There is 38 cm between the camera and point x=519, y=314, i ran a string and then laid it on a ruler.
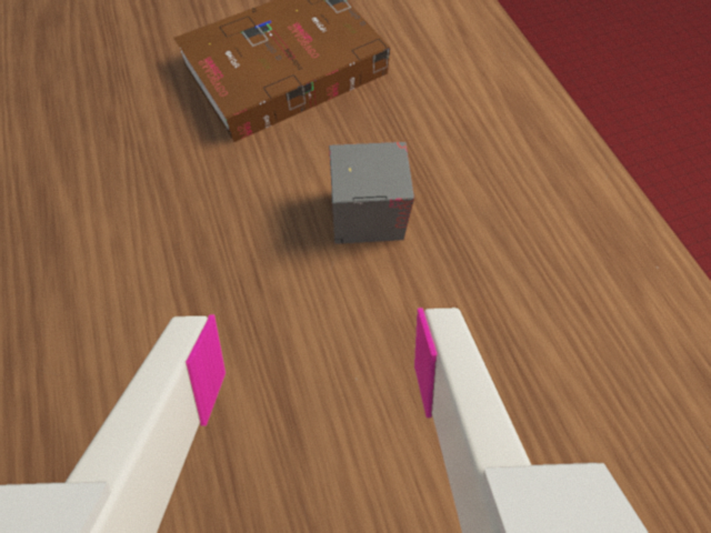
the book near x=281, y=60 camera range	45.6 cm
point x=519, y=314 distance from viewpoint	38 cm
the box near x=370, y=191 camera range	34.5 cm
